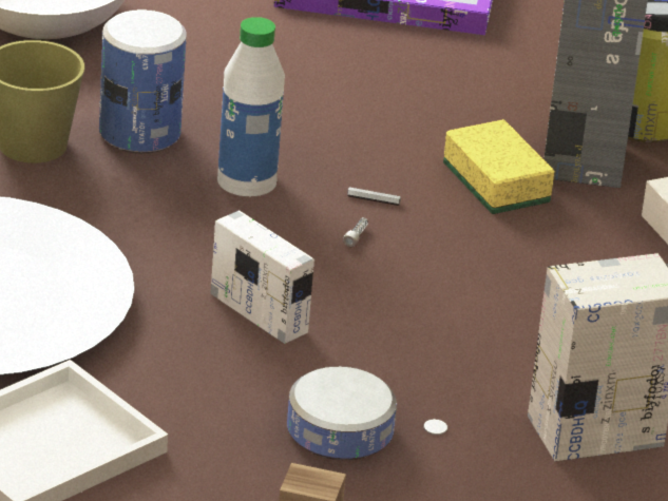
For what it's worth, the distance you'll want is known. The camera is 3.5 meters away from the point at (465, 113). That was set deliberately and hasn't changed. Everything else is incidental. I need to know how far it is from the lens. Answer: 3.5 meters
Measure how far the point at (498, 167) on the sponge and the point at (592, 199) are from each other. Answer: 0.11 meters
